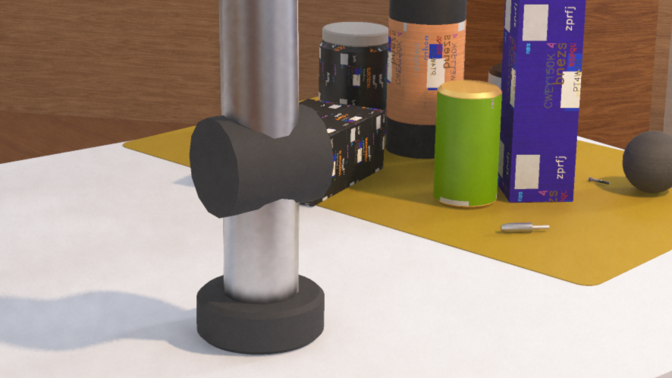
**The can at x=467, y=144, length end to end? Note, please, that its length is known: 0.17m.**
0.17m.

